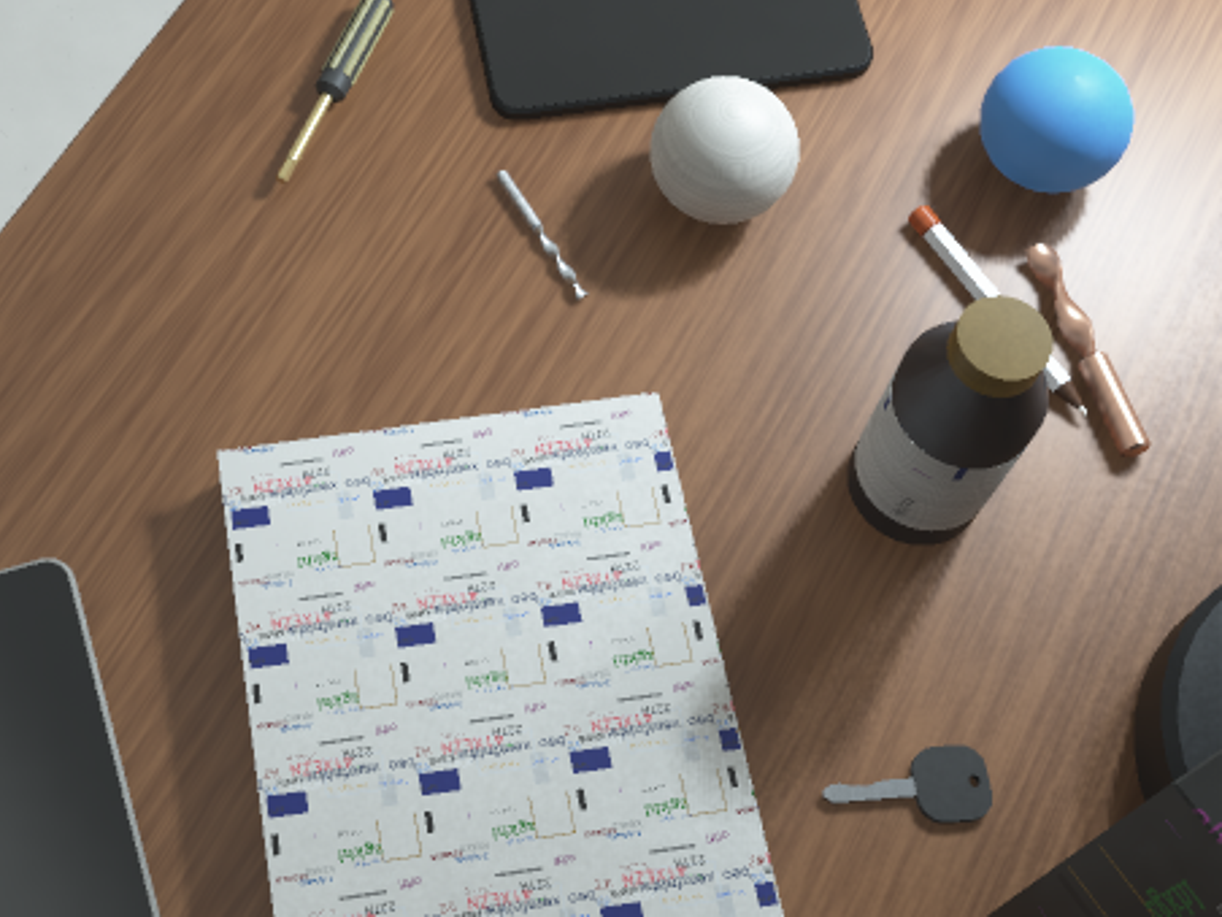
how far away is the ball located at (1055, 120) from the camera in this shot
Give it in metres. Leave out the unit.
0.757
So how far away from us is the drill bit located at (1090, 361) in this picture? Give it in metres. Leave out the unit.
0.753
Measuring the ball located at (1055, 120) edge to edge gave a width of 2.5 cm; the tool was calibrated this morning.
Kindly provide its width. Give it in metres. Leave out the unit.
0.025
